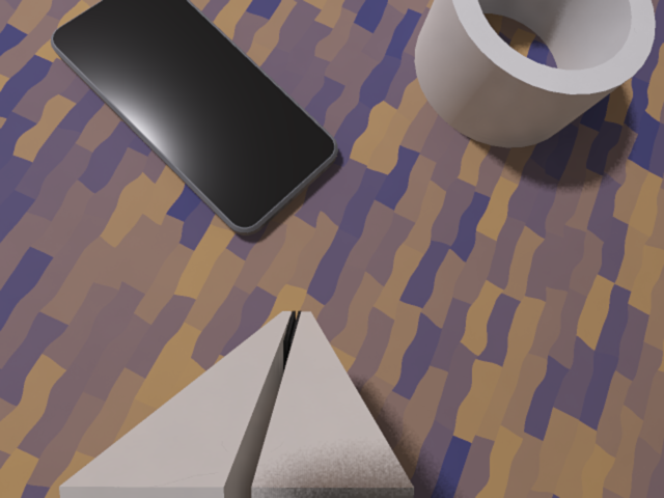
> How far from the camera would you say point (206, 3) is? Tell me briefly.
It's 8.1 in away.
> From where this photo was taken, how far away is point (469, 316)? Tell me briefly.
Its depth is about 7.3 in.
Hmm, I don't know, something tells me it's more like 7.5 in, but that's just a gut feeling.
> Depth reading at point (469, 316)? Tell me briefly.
It's roughly 7.3 in from the lens.
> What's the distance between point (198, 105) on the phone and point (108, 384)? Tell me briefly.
I get 5.2 in.
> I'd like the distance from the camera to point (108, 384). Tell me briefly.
It's roughly 6.3 in from the lens.
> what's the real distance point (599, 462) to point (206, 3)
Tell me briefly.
I get 12 in.
